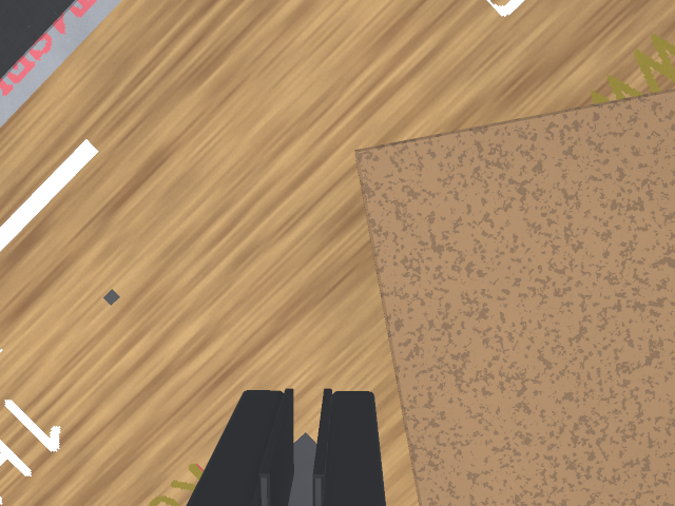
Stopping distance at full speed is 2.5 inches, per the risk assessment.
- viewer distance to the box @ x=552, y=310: 6.2 inches
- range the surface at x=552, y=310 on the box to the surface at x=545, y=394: 0.9 inches
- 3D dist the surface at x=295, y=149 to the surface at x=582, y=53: 4.4 inches
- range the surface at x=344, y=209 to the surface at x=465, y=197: 3 inches
